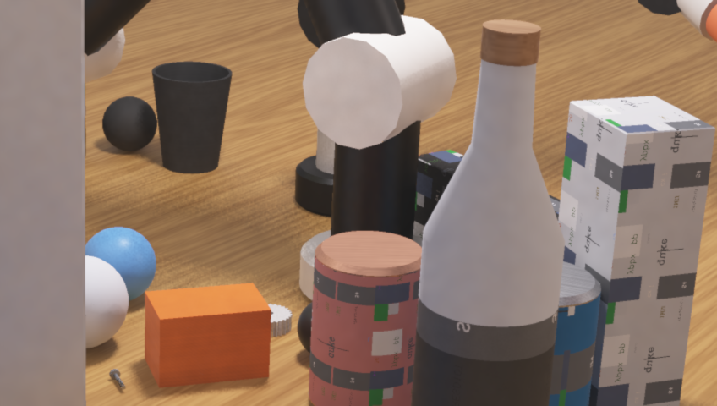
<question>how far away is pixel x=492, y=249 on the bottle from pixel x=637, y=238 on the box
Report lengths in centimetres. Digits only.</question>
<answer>20.9</answer>
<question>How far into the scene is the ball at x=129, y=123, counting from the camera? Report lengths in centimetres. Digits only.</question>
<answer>154.3</answer>
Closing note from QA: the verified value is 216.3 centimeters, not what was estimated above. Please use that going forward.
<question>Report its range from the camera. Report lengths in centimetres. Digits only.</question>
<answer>216.3</answer>
